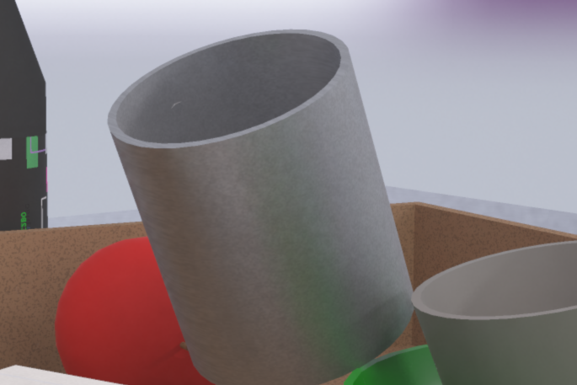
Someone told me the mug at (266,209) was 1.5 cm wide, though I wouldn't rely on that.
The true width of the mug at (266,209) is 7.9 cm.
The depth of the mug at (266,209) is 45.6 cm.
